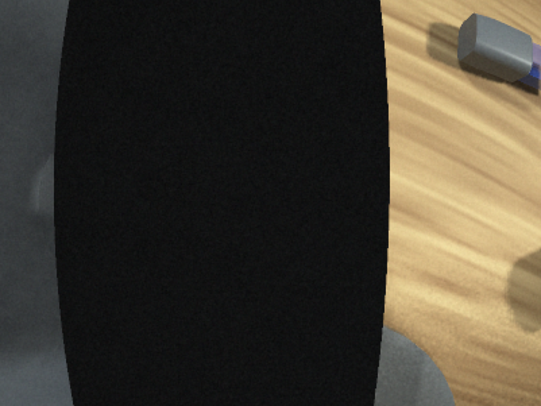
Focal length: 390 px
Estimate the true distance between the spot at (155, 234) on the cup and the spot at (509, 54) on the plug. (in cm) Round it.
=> 12 cm
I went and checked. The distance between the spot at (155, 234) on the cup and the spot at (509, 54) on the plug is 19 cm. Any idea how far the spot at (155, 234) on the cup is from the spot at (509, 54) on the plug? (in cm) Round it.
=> 19 cm
